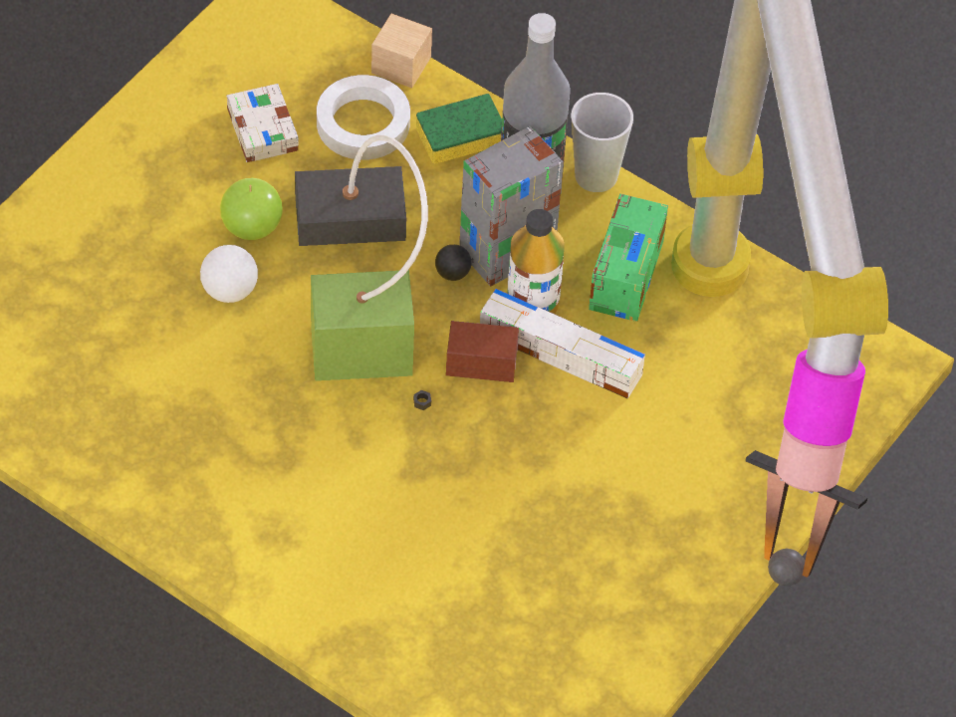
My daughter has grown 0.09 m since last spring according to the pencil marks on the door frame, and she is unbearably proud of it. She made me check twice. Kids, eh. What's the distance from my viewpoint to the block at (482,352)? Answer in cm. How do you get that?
Physical size ≈ 7.8 cm
Endpoints: (447, 348), (515, 354)
Apparent size = sqrt((515 - 447)^2 + (354 - 348)^2) = 68 px
Focal length ≈ 3450 px
Depth = focal length * physical size / apparent size = 3450 * 7.8 / 68 = 395.7 cm
